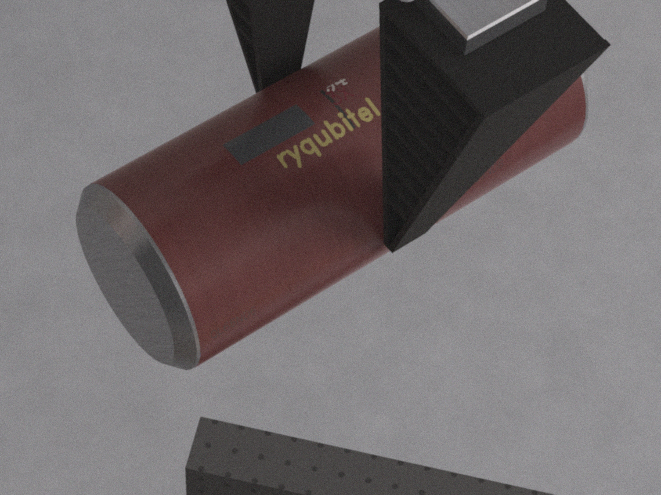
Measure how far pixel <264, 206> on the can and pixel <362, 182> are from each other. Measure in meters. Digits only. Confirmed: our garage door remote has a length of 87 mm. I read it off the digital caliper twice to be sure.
0.027
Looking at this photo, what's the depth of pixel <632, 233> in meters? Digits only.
2.098
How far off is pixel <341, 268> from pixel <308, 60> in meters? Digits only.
1.724
